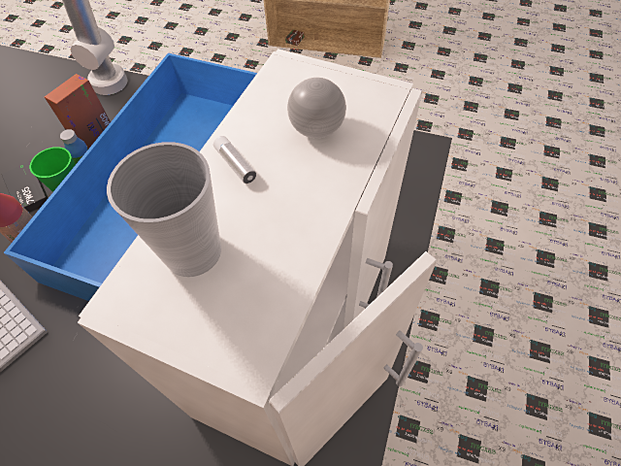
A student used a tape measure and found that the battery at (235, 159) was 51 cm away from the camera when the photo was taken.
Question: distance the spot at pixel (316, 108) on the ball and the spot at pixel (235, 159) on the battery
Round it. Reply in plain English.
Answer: A straight line from the spot at pixel (316, 108) on the ball to the spot at pixel (235, 159) on the battery would be 10 cm long.

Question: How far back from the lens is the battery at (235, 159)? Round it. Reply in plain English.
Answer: The battery at (235, 159) sits 51 cm from the camera.

